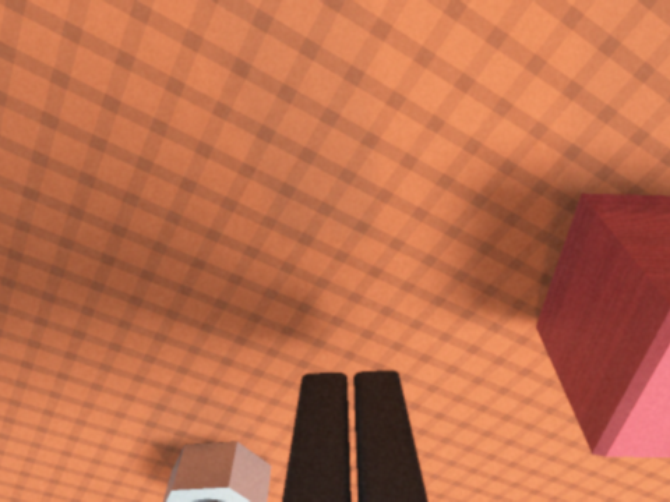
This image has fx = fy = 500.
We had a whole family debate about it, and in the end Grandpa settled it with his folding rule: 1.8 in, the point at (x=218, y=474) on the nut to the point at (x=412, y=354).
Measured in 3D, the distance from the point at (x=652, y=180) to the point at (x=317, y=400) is 2.2 in.
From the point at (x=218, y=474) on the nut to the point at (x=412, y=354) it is 1.8 in.
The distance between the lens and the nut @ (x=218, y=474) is 3.9 in.
